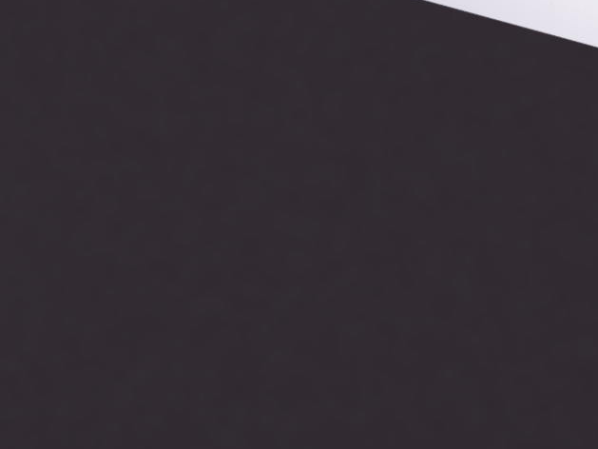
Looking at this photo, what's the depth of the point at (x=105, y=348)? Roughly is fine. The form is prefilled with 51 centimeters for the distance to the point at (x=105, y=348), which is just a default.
Close to 86 centimeters.
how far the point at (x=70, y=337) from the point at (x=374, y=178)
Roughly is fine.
Somewhere around 14 centimeters.
